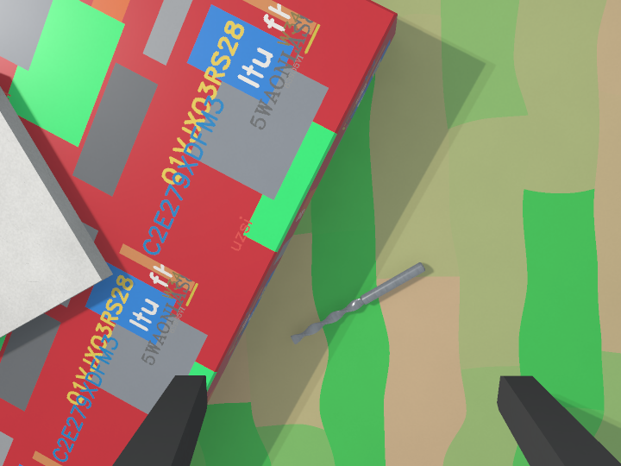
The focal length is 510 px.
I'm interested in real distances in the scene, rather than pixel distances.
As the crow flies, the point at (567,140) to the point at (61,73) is 0.169m.
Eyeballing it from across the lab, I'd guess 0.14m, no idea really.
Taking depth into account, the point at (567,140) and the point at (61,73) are 0.169m apart.
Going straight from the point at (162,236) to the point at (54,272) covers 0.038m.
